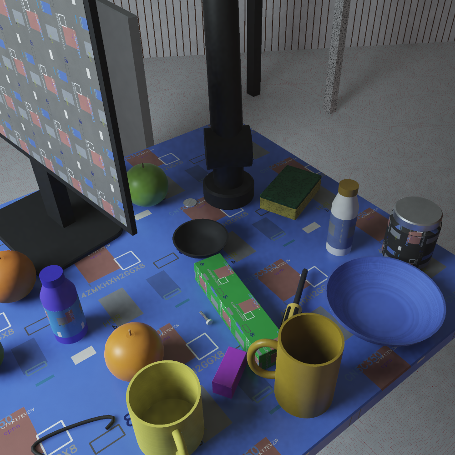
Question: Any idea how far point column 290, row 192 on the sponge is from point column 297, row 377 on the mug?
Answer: 42.5 centimetres

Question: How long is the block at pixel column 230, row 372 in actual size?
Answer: 6.3 centimetres

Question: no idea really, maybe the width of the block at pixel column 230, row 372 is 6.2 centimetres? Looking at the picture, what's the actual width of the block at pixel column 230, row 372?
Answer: 3.1 centimetres

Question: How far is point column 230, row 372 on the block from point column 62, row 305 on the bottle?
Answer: 23.7 centimetres

